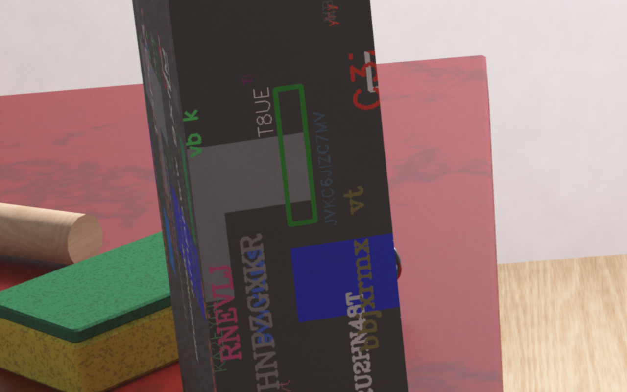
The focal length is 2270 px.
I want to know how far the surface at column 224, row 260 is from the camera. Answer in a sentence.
The surface at column 224, row 260 has a depth from the camera of 68.6 centimetres.

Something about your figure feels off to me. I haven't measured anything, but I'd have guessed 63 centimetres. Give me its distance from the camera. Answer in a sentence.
Relative to the camera, the surface at column 224, row 260 sits at a depth of 68.6 centimetres.

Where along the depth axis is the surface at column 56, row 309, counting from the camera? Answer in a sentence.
The camera sees the surface at column 56, row 309 at a depth of 92.3 centimetres.

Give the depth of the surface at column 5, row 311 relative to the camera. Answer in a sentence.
Seen from the camera, the surface at column 5, row 311 lies at a depth of 93.2 centimetres.

